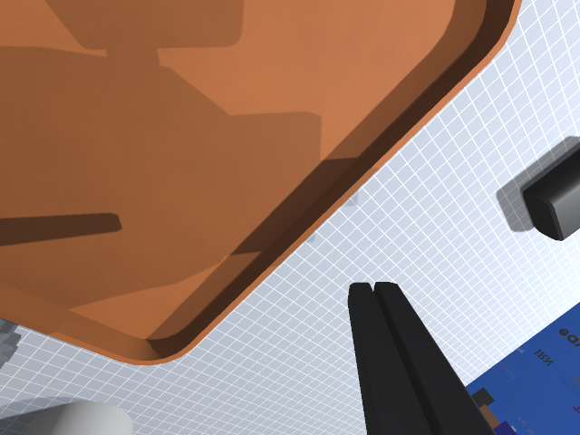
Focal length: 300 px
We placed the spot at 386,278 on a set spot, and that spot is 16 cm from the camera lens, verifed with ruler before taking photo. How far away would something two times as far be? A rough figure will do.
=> Going by the figure you gave, it's 32 cm.
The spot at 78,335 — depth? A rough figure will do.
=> Depth: 12 cm.
